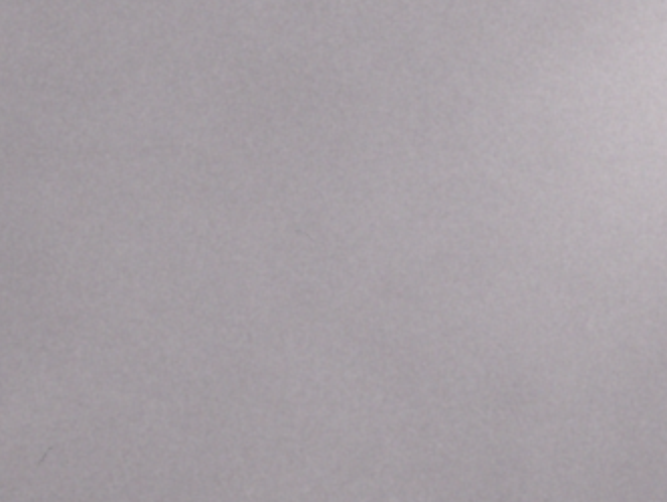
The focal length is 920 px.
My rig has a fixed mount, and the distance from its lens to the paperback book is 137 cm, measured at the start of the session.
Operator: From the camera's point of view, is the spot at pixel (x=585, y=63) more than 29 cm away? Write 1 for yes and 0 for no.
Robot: 0
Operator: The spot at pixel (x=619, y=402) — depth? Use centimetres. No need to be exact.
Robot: That's 19 cm.
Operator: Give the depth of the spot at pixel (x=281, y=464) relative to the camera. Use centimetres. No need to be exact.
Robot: Maybe 19 cm.
